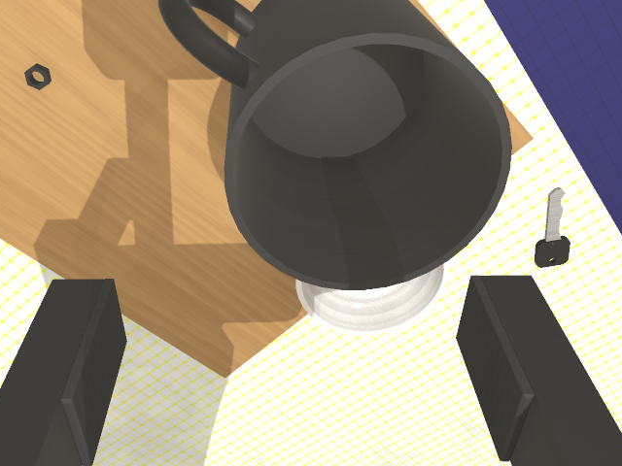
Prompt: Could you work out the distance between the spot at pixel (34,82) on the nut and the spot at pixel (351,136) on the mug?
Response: about 151 mm

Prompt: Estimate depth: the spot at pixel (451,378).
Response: about 401 mm

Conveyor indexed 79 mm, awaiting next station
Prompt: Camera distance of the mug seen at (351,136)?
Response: about 290 mm

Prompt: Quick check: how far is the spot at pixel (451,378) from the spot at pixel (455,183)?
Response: about 216 mm

